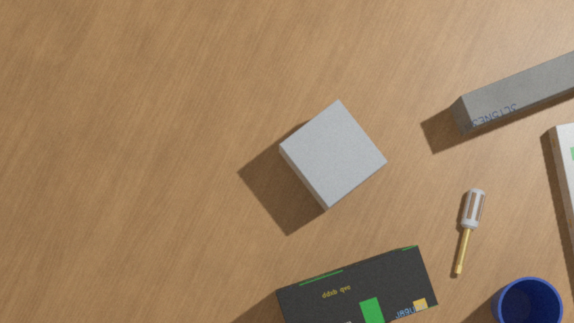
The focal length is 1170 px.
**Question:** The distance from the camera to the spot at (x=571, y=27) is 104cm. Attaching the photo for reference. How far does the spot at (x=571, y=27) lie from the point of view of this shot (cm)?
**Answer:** 104cm

